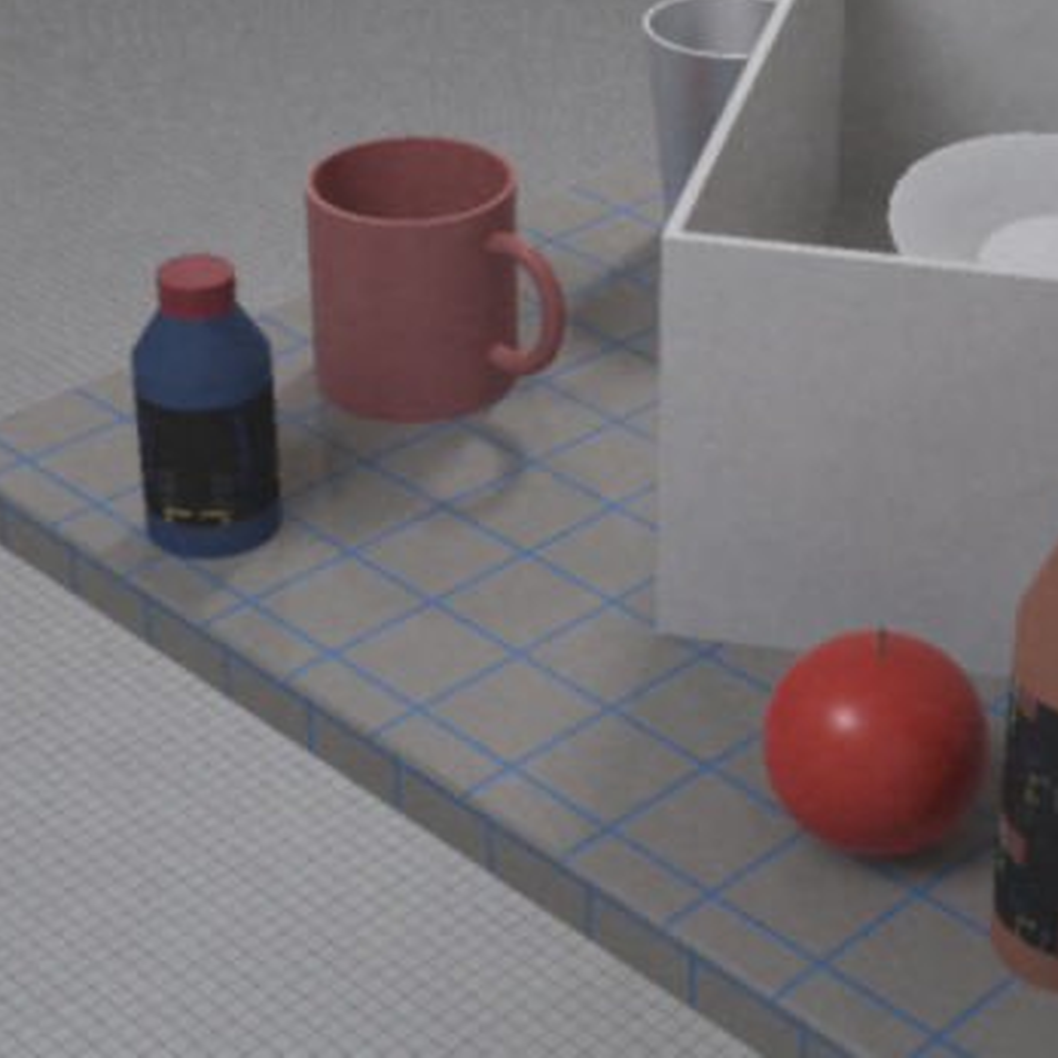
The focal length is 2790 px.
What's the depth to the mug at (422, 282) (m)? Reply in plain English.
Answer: The z-distance from the camera to the mug at (422, 282) is 1.174 m.
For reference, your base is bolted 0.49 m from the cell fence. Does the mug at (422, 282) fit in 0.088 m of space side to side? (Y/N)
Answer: N
